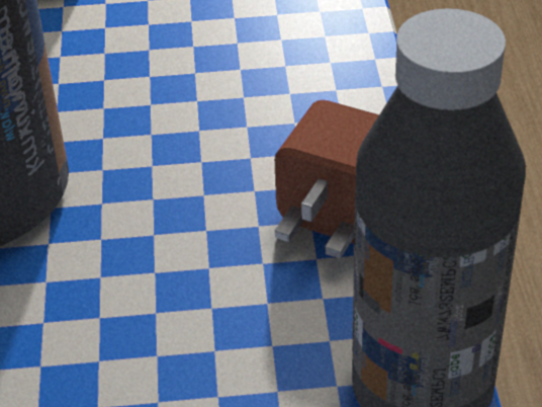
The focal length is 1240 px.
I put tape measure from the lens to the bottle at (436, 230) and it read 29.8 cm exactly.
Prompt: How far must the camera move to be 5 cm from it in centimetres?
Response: 24.8

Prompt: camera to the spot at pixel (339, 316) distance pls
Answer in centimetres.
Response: 39

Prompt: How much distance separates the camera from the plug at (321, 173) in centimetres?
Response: 39.6

